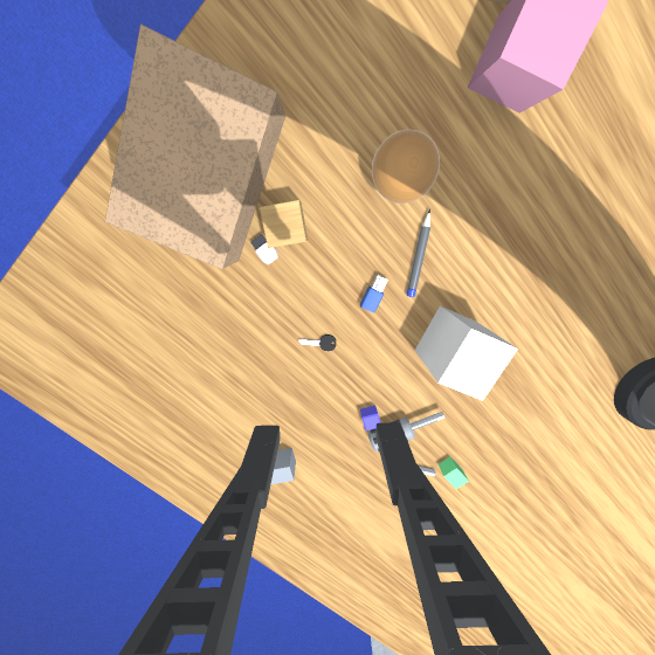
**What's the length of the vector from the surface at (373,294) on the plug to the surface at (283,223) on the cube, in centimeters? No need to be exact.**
11cm.

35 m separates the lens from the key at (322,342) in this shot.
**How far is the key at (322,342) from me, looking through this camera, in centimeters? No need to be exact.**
35 m can't be right. It looks like about 35cm.

